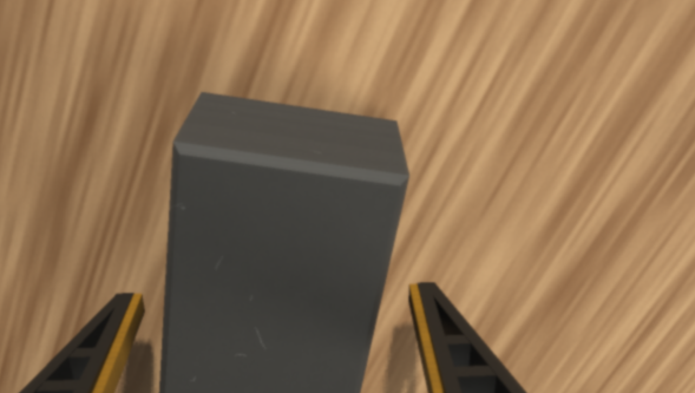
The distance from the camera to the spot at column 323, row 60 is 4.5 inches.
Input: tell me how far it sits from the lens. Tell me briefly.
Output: Based on your figure, 4.5 inches.
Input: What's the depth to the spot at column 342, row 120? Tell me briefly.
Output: 4.5 inches.
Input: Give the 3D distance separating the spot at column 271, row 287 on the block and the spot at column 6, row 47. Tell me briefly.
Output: Straight line: 2.4 inches.
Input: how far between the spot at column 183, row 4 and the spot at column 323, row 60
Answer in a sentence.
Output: It comes to 1 inch.
